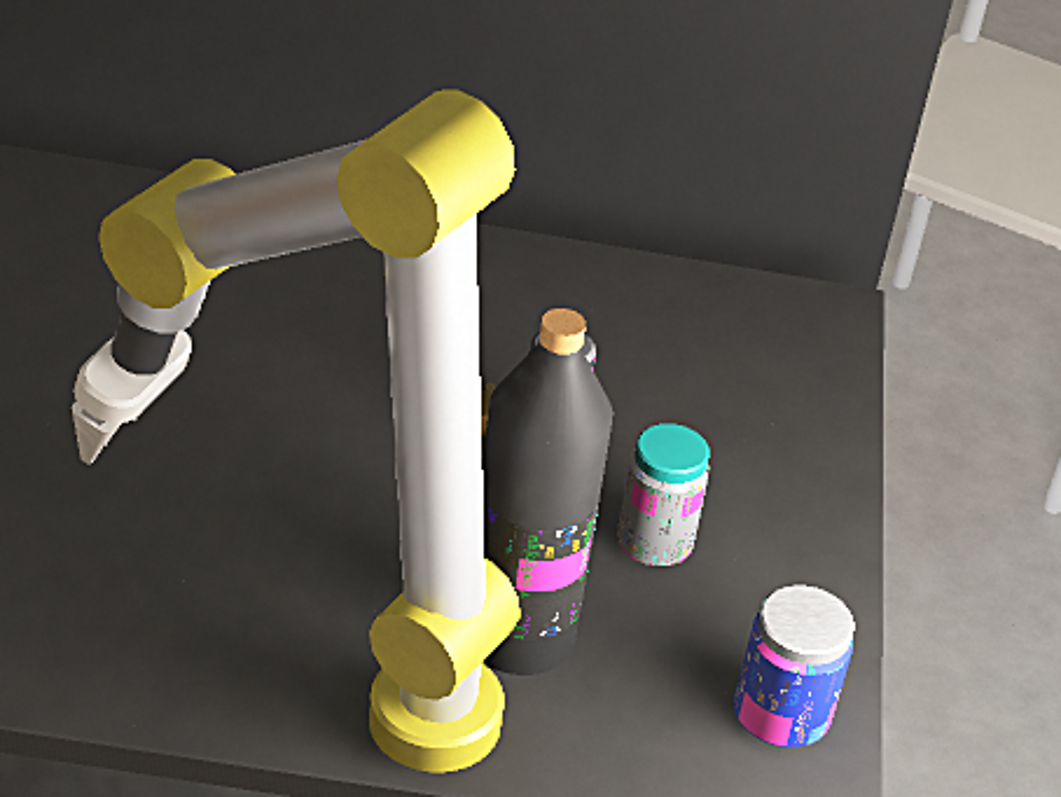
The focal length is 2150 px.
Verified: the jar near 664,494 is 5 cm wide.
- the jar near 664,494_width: 5 cm.
